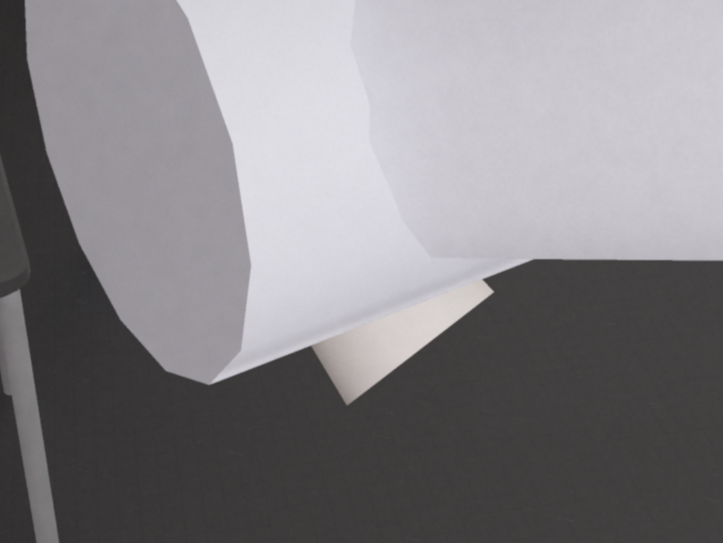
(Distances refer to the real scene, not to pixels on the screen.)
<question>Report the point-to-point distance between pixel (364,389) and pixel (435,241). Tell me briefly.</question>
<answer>My estimate is 0.259m.</answer>
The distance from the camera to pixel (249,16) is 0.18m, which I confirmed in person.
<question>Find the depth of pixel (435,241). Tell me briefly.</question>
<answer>It's 0.2m away.</answer>
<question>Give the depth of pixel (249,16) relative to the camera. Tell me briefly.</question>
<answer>0.18m, going by the figure you gave.</answer>
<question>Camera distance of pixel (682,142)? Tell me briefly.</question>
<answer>0.155m.</answer>
